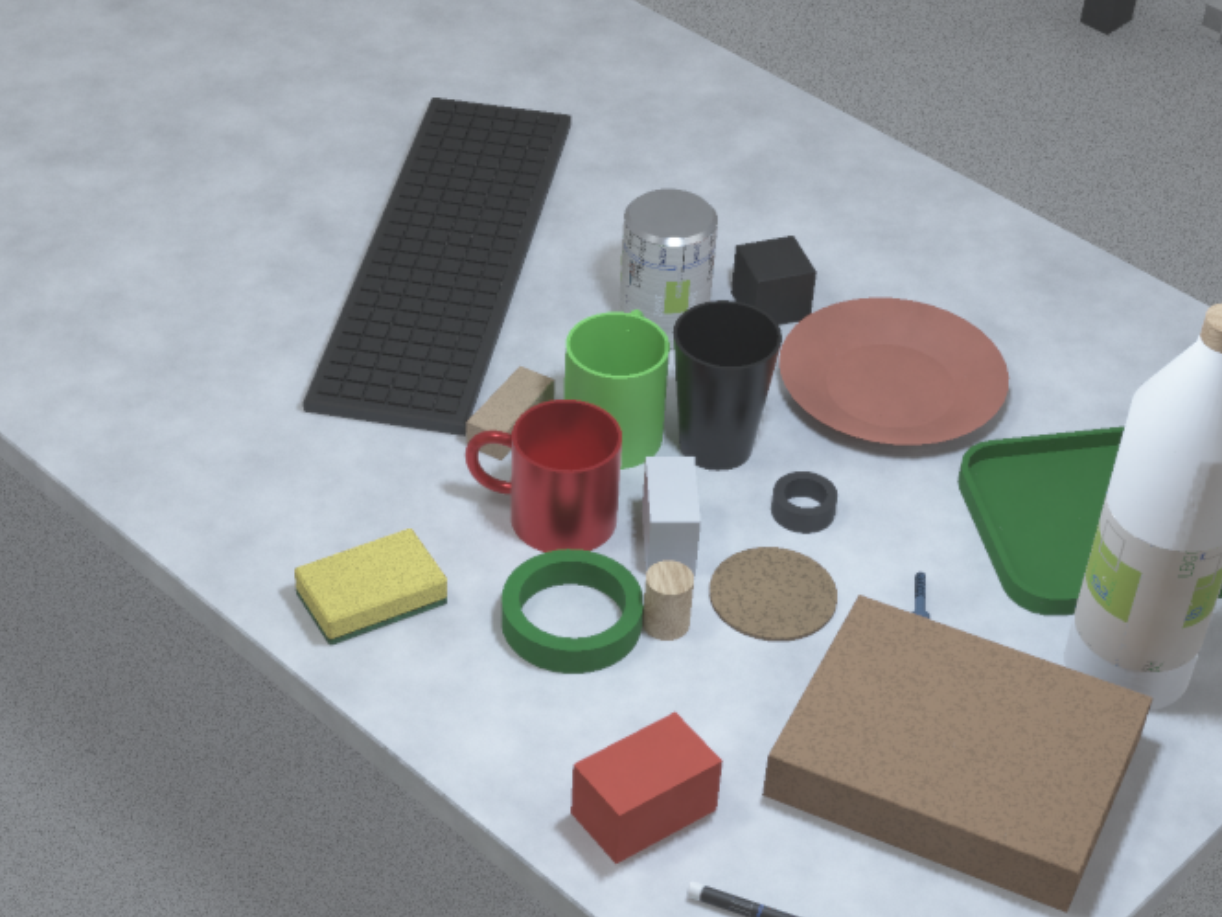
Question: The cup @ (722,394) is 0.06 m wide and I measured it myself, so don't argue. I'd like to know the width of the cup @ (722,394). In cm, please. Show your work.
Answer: Physical span = 6.0 cm (your figure)
No estimate is needed, so the answer is 6.0 cm.
